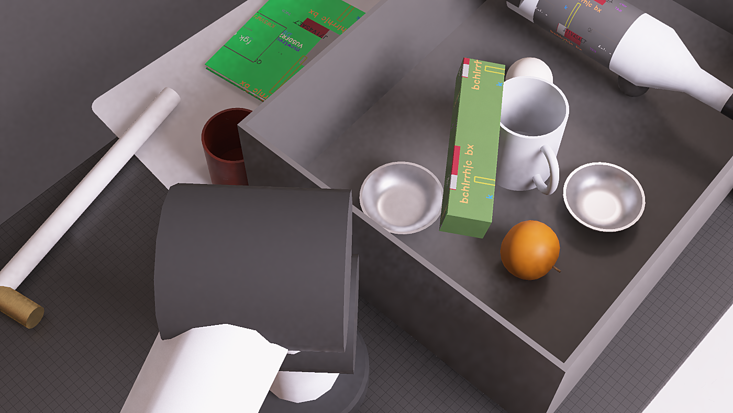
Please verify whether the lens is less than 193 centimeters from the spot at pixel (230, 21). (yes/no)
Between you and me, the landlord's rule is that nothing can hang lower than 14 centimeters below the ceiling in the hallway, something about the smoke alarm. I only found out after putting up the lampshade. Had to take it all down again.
yes
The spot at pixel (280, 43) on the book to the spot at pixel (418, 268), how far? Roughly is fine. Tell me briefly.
~45 centimeters
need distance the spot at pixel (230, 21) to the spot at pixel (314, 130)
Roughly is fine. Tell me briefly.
Approximately 25 centimeters.
